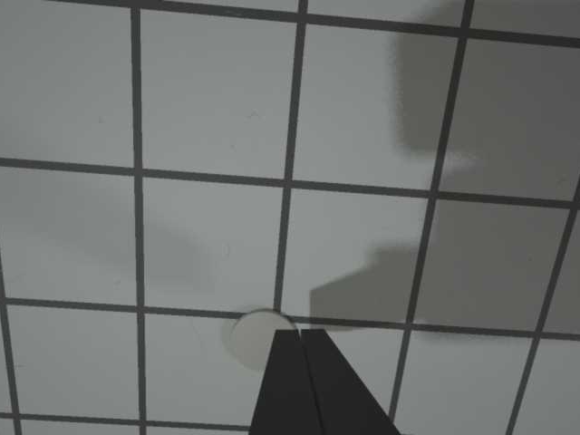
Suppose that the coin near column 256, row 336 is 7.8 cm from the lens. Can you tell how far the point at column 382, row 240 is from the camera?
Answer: 7.7 cm
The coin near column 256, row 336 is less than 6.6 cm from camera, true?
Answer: no
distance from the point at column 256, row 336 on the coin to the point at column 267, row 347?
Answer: 0.5 cm
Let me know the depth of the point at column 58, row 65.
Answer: 6.2 cm
